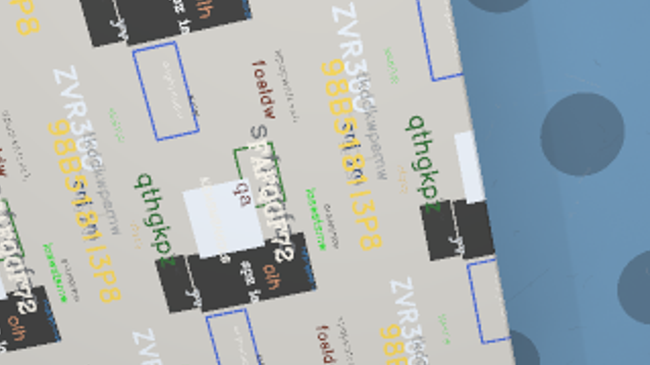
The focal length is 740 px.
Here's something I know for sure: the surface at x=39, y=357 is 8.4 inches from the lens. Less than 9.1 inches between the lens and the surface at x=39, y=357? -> yes
